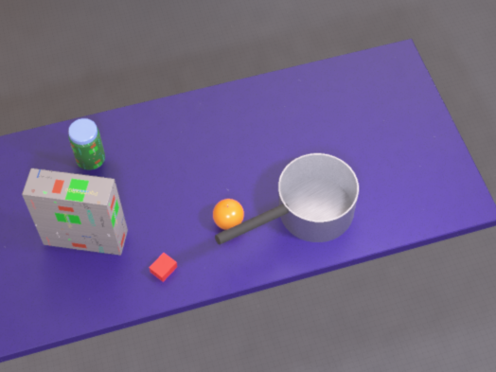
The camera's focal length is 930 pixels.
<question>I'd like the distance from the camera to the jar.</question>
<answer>around 2.02 m</answer>
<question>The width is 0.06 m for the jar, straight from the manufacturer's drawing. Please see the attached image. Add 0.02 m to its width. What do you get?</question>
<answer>0.08 m</answer>
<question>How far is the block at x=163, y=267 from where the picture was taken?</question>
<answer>around 1.84 m</answer>
